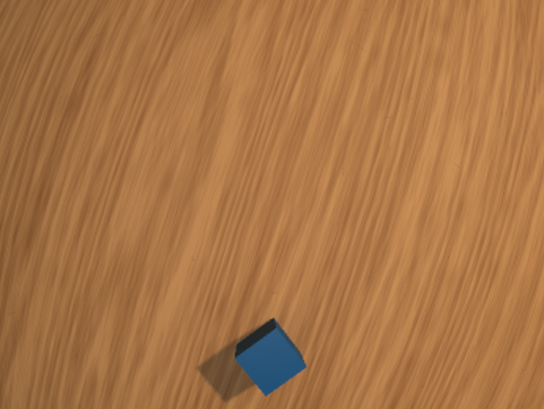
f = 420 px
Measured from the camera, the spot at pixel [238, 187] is 0.24 meters away.
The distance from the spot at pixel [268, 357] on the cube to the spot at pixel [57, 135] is 0.19 meters.
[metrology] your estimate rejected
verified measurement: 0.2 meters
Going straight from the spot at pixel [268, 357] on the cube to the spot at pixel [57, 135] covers 0.2 meters.
